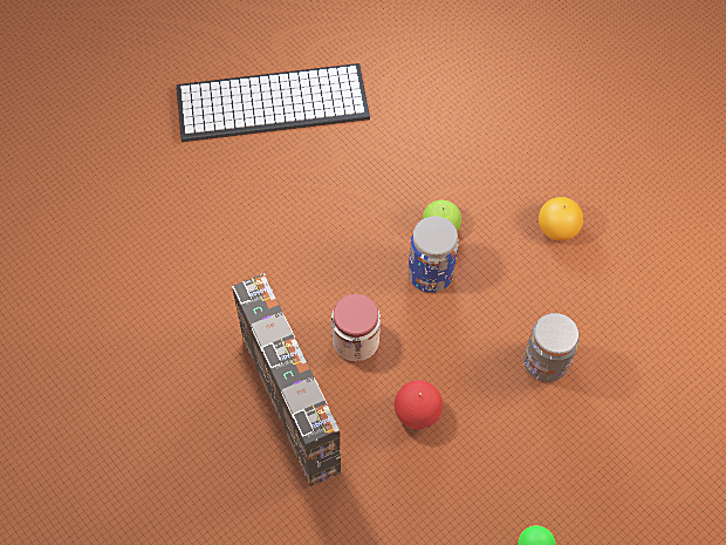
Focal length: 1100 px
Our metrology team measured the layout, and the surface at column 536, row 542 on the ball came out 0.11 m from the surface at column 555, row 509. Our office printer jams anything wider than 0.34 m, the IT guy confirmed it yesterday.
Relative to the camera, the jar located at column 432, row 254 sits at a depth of 2.03 m.
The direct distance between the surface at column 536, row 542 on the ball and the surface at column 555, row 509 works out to 0.11 m.
